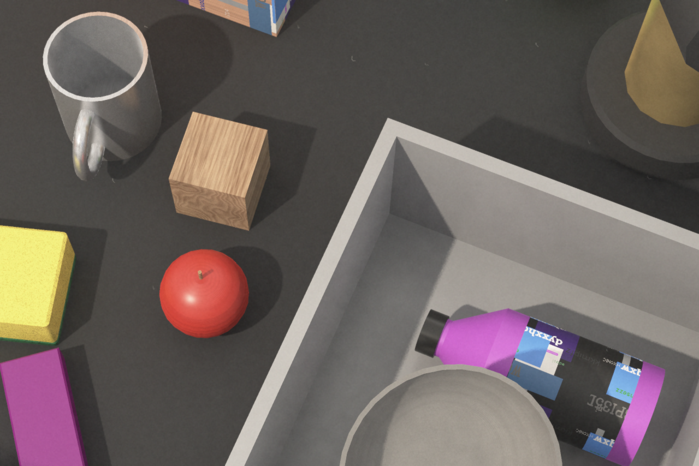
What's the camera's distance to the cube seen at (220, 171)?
about 37.8 inches
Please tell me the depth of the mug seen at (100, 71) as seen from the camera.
about 40.8 inches
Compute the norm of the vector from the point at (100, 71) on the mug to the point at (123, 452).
about 11.3 inches
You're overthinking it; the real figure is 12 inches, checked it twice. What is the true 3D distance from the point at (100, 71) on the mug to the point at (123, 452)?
12 inches
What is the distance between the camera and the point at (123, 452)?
about 39 inches
